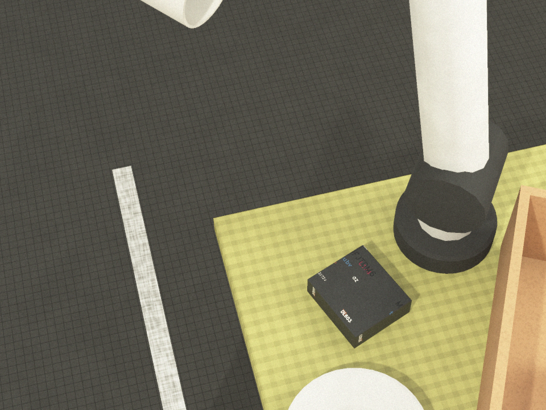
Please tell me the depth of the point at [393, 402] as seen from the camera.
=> 103.2 centimeters
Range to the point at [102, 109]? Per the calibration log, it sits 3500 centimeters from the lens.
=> Roughly 230.4 centimeters. The 3500 centimeters figure must have the wrong number or unit.
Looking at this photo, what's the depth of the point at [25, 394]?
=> 191.8 centimeters
